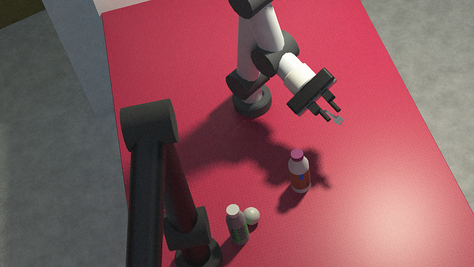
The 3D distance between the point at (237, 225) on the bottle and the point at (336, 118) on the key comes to 0.35 m.
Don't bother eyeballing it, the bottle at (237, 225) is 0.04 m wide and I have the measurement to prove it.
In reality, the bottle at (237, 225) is 0.04 m wide.
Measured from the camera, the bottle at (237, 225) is 1.46 m away.
